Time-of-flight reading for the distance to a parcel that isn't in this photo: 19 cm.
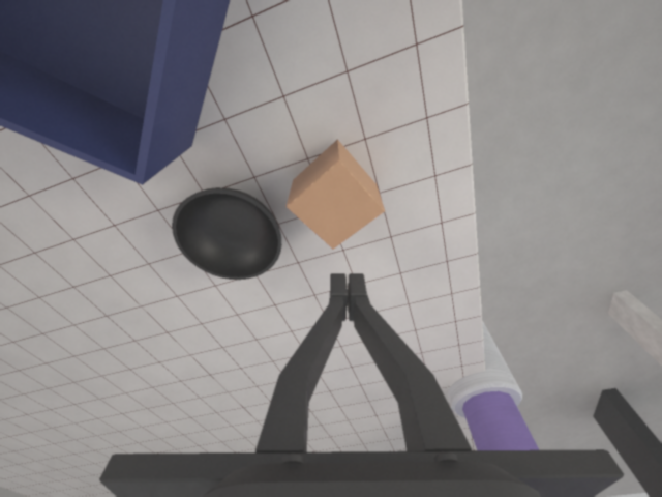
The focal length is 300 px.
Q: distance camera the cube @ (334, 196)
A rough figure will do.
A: About 19 cm
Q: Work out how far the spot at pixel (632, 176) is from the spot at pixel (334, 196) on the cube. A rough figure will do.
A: About 133 cm
